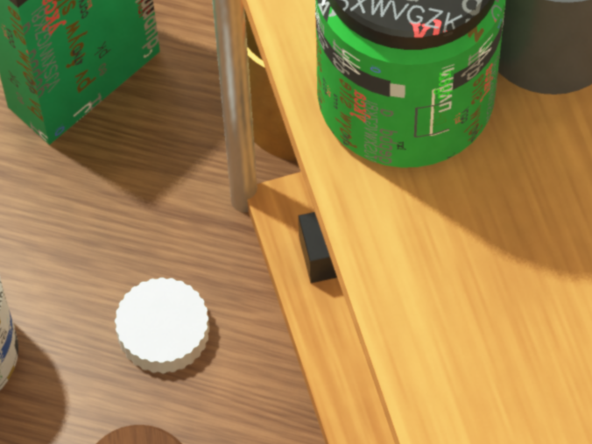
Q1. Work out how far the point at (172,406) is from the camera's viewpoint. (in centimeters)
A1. Around 148.2cm.

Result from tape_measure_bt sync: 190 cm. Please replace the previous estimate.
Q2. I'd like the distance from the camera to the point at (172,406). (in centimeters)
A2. 190cm.

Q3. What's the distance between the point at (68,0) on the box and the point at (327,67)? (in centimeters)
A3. Around 42.6cm.

